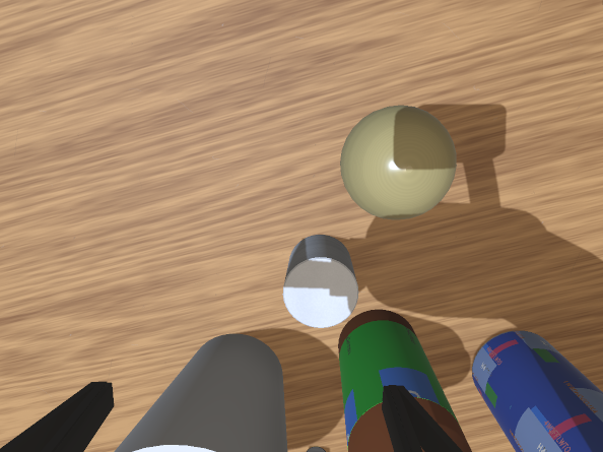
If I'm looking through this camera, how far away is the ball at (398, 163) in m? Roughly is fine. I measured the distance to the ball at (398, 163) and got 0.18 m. 0.18 m
